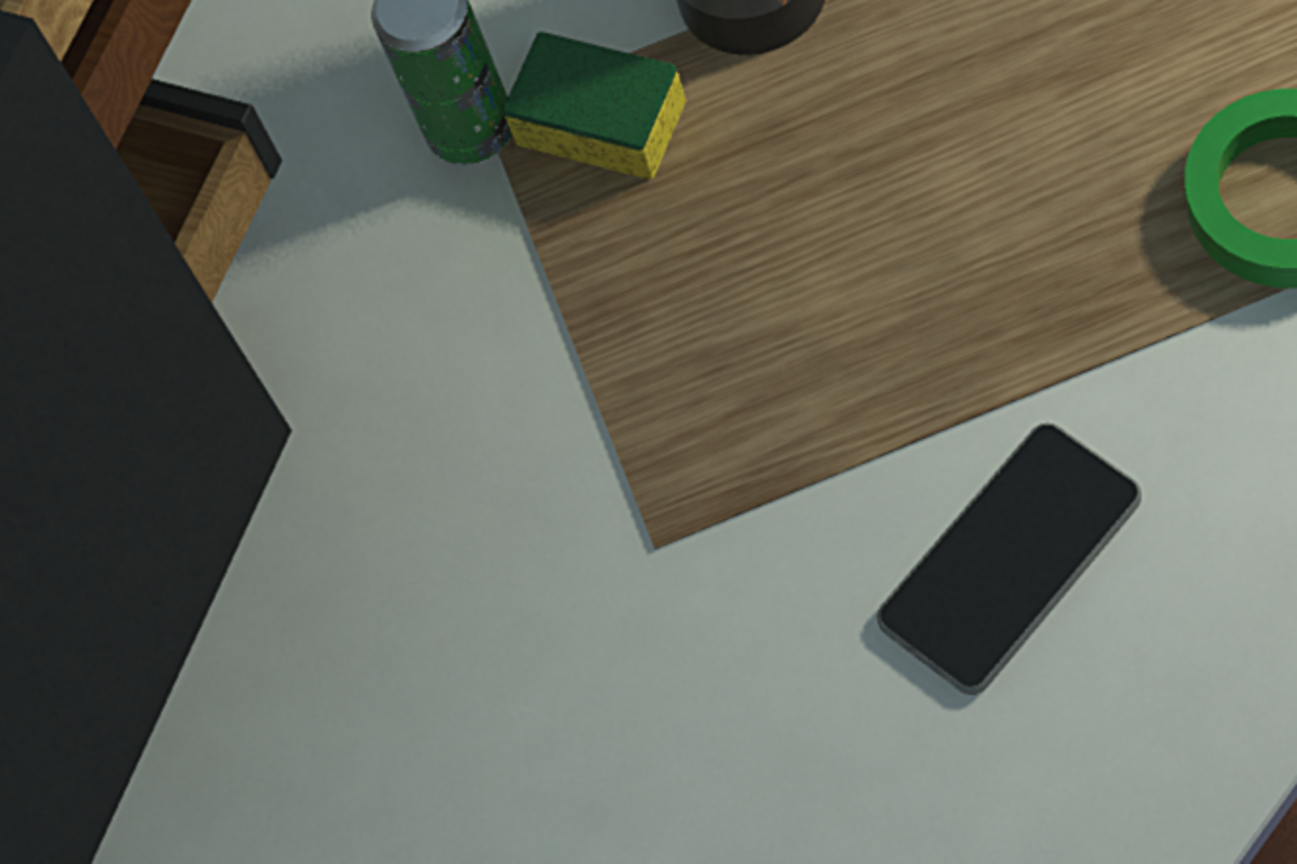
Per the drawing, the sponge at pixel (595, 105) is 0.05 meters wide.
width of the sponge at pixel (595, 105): 0.05 meters
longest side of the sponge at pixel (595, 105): 0.07 meters
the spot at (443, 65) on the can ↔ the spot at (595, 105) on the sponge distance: 0.08 meters
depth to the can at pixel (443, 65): 1.35 meters
